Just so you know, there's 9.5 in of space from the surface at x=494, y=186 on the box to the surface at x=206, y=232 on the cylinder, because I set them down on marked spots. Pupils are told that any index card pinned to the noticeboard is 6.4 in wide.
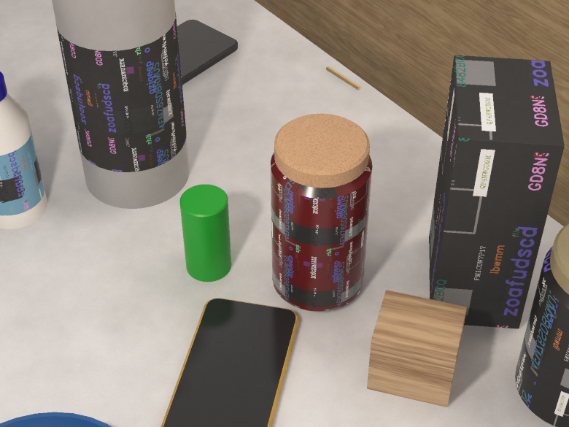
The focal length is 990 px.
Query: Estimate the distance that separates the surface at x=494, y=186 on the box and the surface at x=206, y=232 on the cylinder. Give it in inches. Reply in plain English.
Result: Straight line: 9.5 in.
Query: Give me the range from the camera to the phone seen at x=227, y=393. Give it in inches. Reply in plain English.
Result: The camera is 30 in from the phone seen at x=227, y=393.
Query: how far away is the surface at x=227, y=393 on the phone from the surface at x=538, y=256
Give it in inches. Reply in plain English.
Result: Straight line: 12.2 in.
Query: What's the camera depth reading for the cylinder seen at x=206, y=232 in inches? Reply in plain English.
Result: That's 32.1 in.
